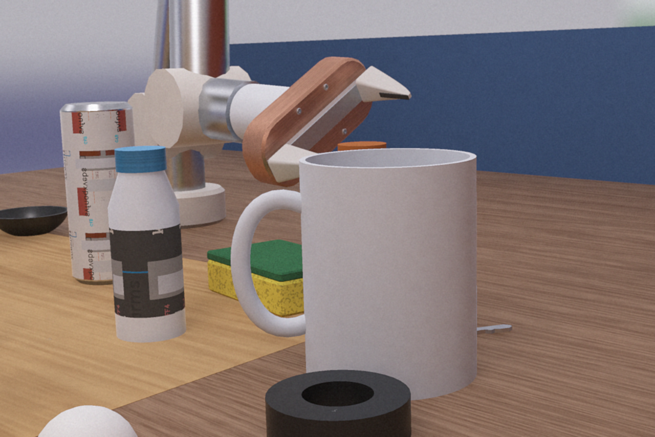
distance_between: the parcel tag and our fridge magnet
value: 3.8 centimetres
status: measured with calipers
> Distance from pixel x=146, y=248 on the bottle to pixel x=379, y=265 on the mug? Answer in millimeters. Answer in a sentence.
From pixel x=379, y=265 on the mug to pixel x=146, y=248 on the bottle it is 170 mm.
